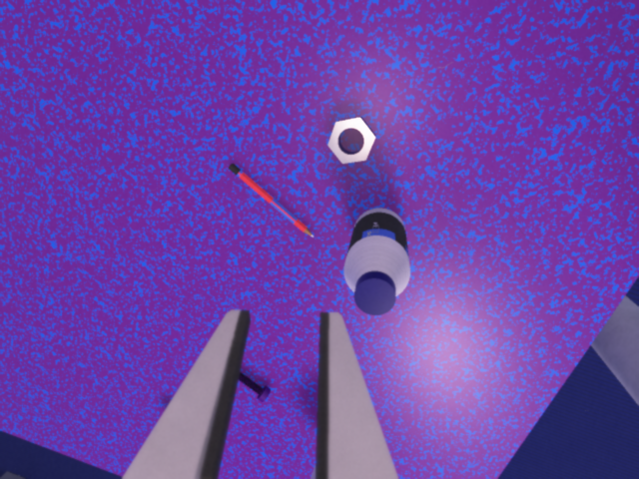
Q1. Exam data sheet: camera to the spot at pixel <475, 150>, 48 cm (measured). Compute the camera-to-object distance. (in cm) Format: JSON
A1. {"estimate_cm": 48}

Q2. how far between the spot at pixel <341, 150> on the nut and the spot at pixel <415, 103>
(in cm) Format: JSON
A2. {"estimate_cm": 10.3}

